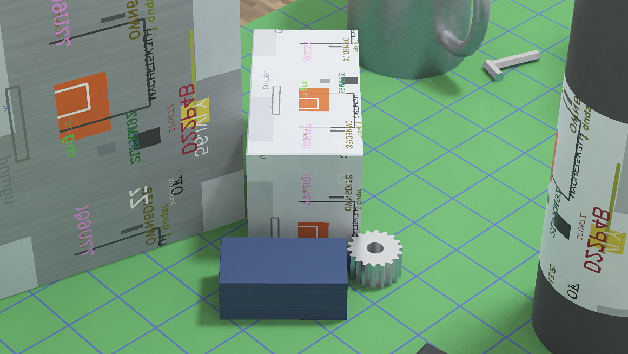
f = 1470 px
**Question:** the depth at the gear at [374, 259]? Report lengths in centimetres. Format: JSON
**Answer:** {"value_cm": 76.2}

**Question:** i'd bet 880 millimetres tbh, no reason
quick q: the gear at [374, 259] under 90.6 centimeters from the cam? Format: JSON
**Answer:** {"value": true}

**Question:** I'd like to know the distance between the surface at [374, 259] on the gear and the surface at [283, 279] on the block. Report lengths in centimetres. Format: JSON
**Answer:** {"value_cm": 5.4}

